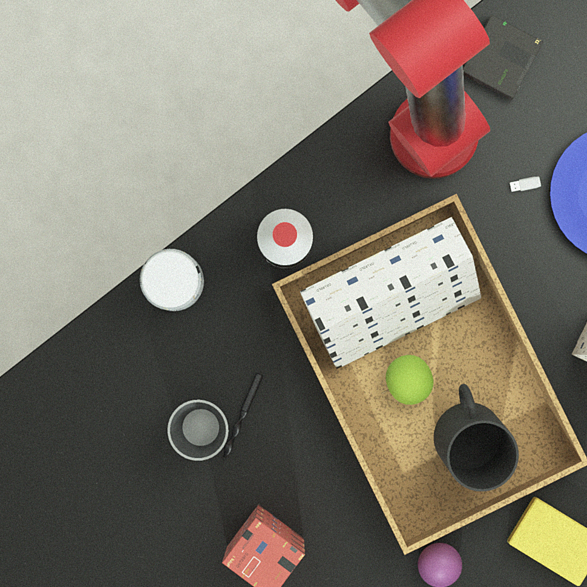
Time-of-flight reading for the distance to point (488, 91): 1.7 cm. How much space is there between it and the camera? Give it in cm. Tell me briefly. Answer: 1.7 cm can't be right. It looks like about 286 cm.
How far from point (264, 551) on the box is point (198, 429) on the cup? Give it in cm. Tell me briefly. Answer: It comes to 27 cm.
